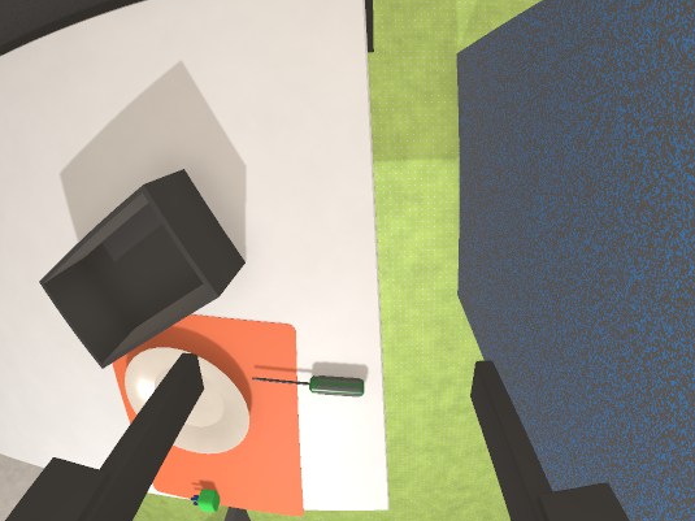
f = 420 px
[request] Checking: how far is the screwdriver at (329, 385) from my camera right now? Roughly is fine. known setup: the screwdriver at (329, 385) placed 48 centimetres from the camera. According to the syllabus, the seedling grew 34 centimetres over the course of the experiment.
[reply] 48 centimetres.
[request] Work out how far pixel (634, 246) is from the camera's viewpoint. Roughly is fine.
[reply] 33 centimetres.
